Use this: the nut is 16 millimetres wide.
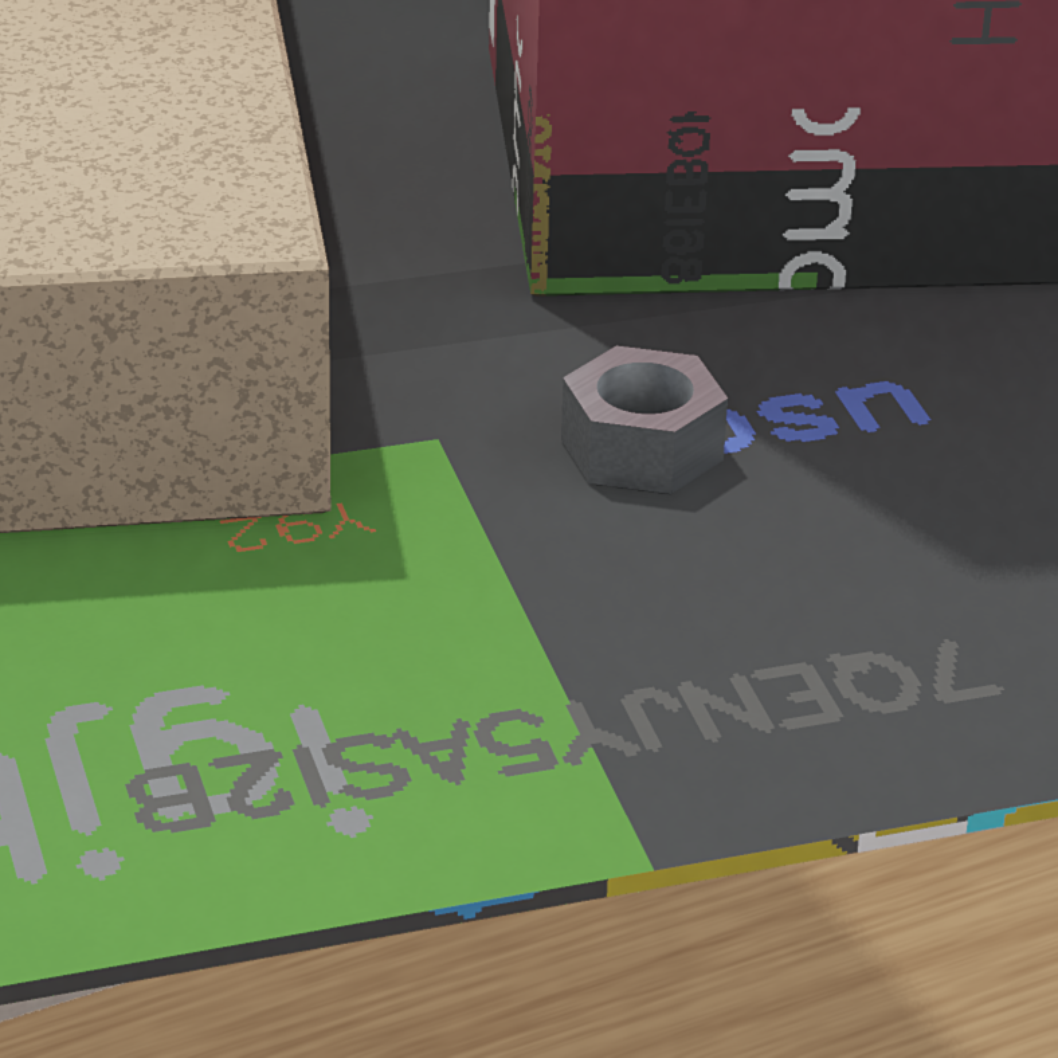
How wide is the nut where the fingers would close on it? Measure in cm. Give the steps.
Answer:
True span ≈ 1.6 cm (as stated)
No estimate is needed, so the answer is 1.6 cm.
